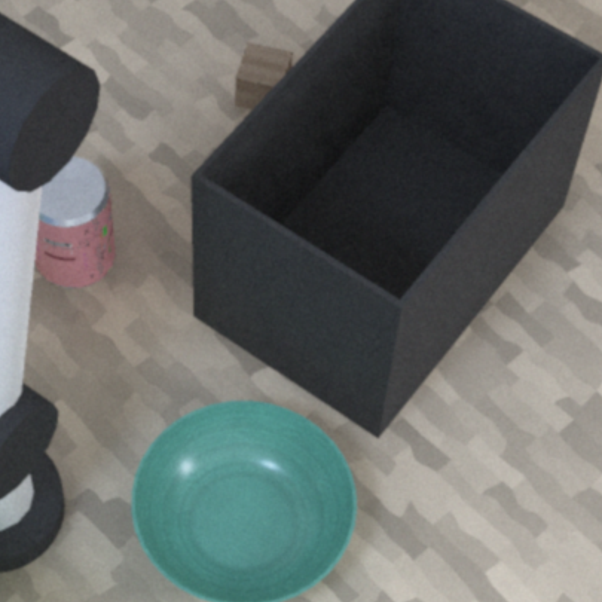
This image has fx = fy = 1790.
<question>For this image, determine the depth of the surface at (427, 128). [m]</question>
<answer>around 1.71 meters</answer>
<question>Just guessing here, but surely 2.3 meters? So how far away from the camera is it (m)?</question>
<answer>around 1.71 meters</answer>
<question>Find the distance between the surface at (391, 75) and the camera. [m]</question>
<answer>around 1.68 meters</answer>
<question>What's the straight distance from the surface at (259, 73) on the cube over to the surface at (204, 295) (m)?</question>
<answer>around 0.25 meters</answer>
